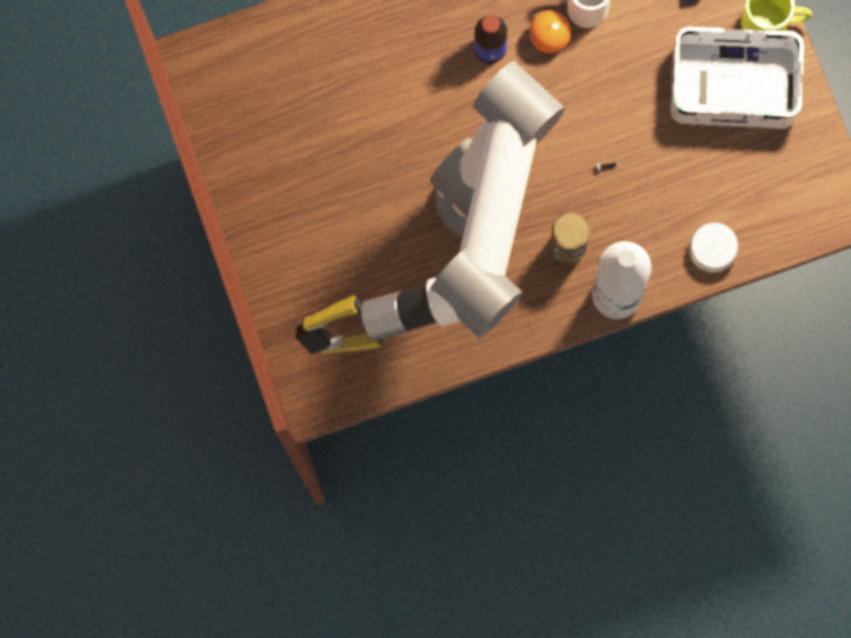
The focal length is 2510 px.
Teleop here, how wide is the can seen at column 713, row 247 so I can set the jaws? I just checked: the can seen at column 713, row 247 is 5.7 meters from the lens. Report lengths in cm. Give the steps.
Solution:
Depth: about 570.0 cm (given)
Edge pixels: (689, 247), (737, 247)
Span in pixels = 737 - 689 = 48 px
Physical span = depth * span in pixels / focal length = 570.0 * 48 / 2510 = 10.9 cm
